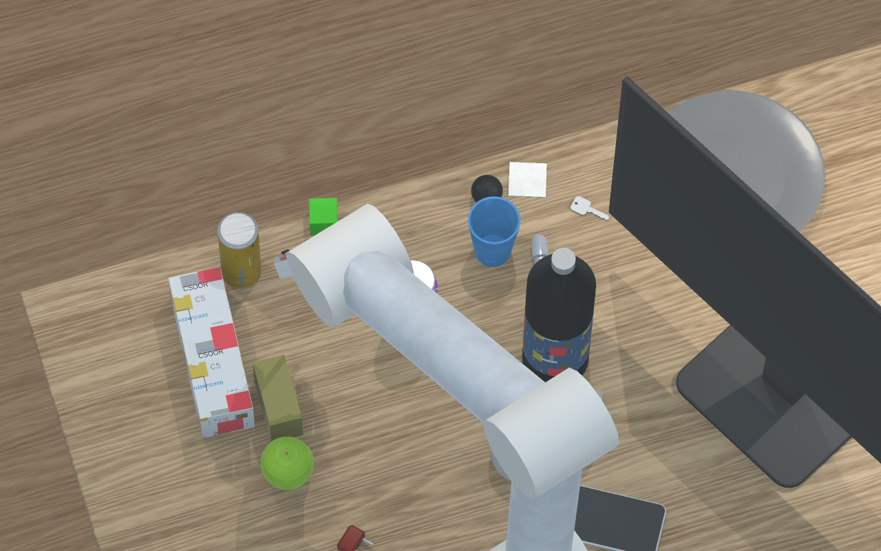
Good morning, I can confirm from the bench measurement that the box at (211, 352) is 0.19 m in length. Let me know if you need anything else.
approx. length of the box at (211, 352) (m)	0.19
